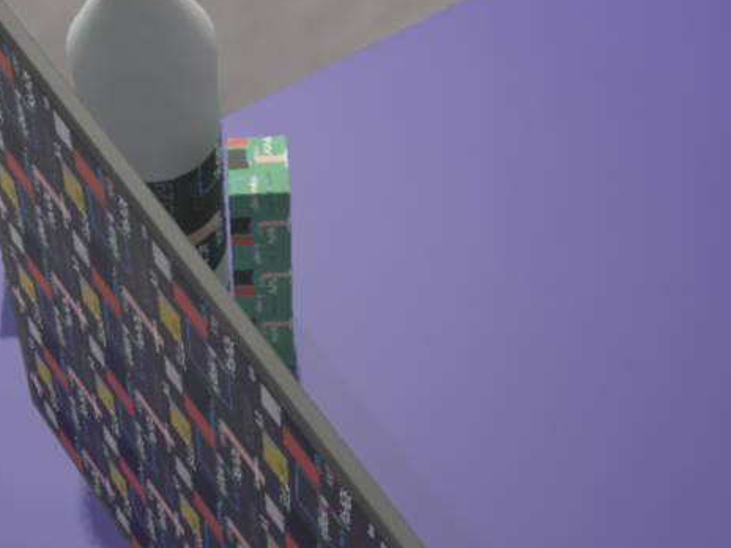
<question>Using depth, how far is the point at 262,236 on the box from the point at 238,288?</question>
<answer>My estimate is 5.4 centimetres.</answer>
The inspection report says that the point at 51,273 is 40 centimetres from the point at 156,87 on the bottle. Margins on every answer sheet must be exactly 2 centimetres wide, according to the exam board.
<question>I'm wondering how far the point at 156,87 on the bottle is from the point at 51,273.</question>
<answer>It's 40 centimetres.</answer>
